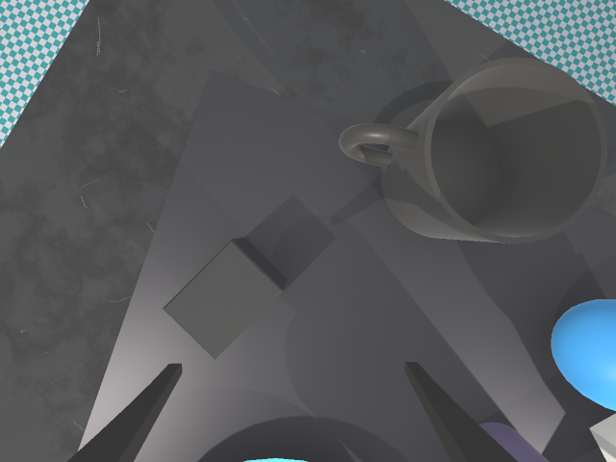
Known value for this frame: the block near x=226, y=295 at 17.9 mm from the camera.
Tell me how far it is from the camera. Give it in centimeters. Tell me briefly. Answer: It looks closer to 17.9 cm, so I'd double-check that 17.9 mm.
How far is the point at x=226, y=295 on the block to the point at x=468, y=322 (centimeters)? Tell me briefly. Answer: ~17.1 cm
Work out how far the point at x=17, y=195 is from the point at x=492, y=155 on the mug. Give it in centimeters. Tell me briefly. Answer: I get 33.4 cm.
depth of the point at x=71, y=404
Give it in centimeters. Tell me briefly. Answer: That's 22.1 cm.
